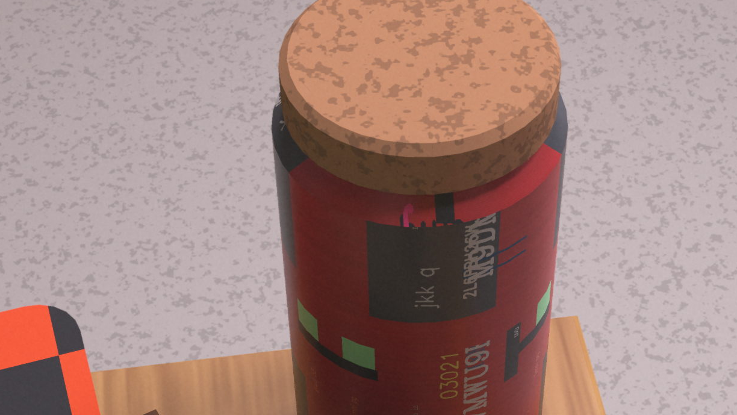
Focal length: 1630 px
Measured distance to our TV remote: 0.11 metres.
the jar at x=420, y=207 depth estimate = 0.34 metres
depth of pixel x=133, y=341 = 1.45 metres
